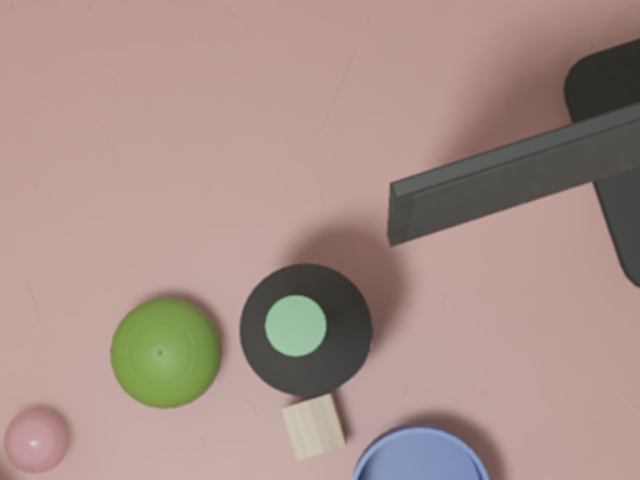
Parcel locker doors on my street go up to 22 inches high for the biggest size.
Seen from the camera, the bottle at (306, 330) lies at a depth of 33 inches.
